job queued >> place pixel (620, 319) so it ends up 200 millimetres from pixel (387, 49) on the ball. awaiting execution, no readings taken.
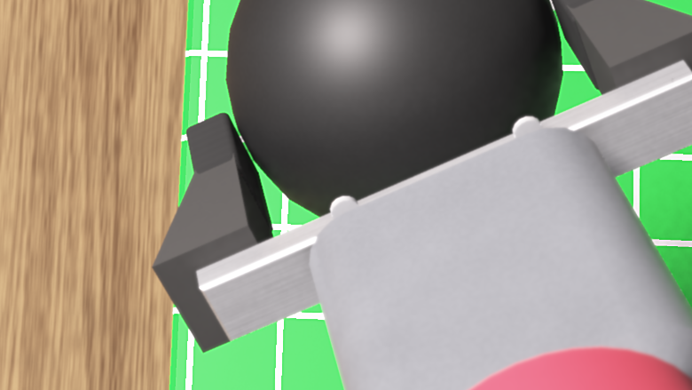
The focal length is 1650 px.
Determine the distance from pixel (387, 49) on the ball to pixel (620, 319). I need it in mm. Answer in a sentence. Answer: My estimate is 84 mm.
